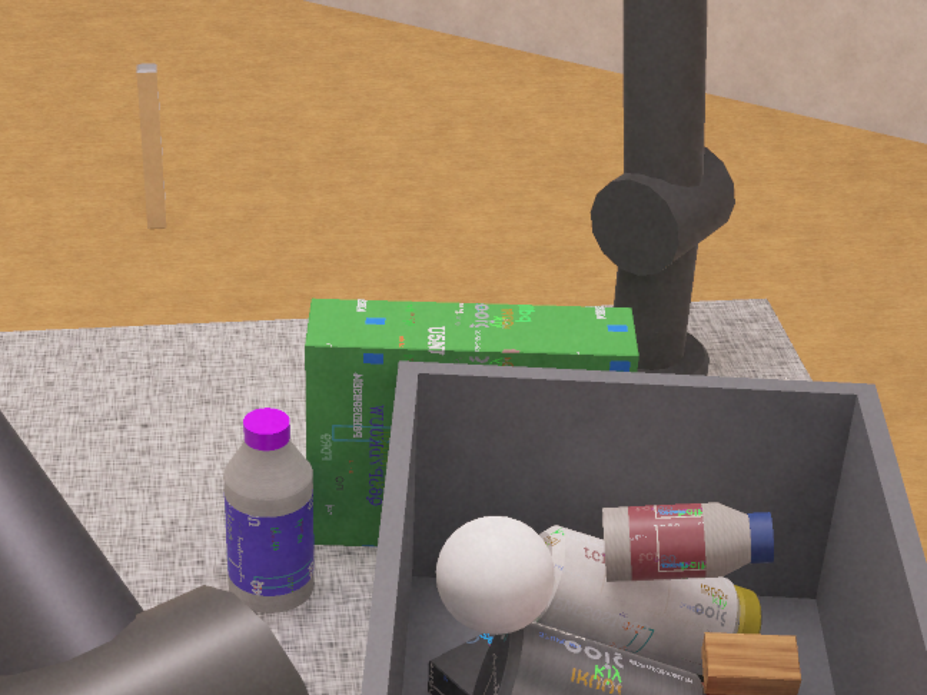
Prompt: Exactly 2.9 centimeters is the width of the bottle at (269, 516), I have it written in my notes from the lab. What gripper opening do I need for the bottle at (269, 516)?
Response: 2.9 centimeters.

